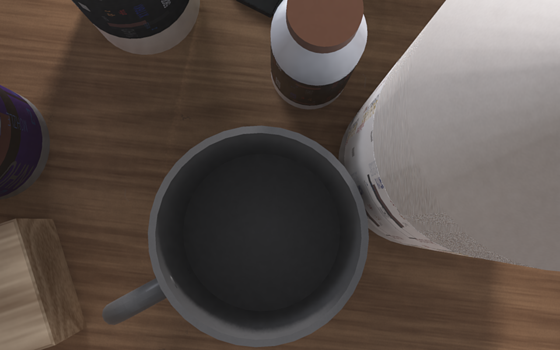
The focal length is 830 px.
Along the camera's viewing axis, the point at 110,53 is 45.3 cm out.
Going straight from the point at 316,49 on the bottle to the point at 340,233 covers 14.3 cm.
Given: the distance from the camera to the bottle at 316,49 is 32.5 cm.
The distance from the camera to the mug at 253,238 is 44.4 cm.
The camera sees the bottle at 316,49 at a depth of 32.5 cm.
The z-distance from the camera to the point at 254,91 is 45.2 cm.
